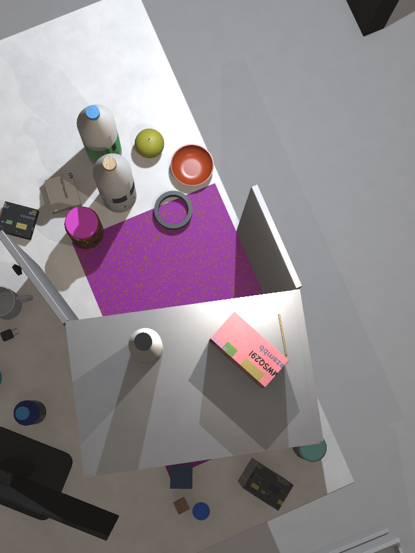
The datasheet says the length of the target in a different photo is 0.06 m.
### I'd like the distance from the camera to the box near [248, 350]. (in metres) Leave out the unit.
1.62

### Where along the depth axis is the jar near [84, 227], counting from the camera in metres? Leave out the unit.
2.07

